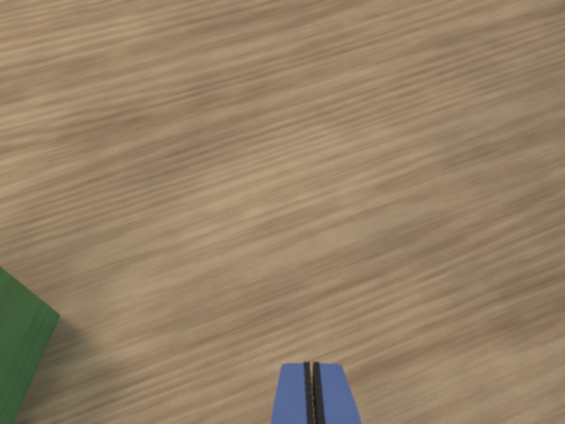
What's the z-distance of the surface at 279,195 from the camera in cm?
25.9 cm

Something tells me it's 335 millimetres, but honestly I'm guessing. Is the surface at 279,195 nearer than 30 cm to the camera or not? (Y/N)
Y

